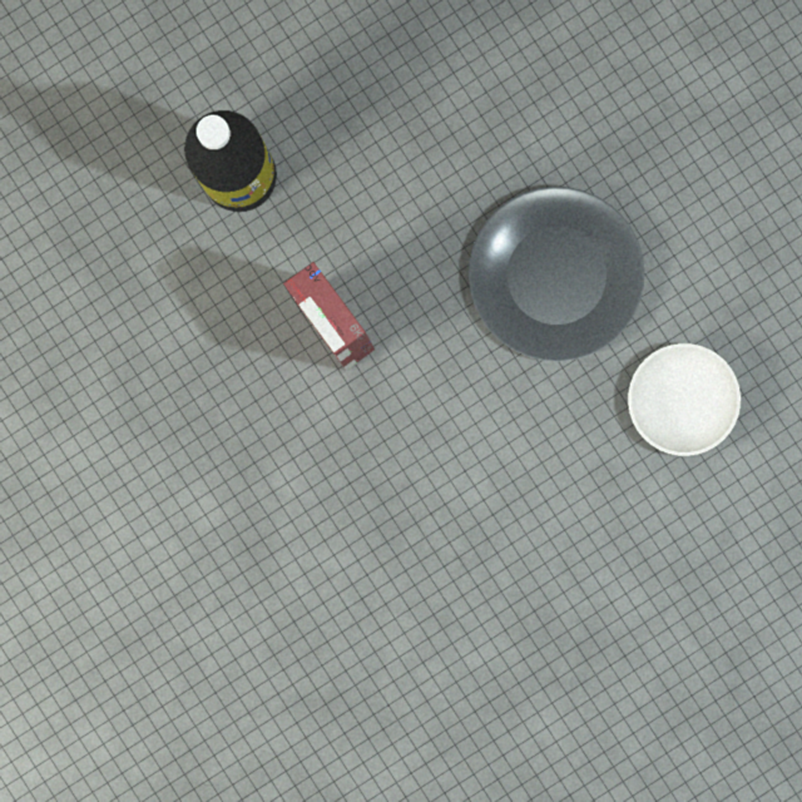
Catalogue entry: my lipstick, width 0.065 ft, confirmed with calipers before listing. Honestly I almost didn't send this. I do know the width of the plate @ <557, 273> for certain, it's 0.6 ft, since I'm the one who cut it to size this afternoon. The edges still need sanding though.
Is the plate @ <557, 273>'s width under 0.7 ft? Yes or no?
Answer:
Yes
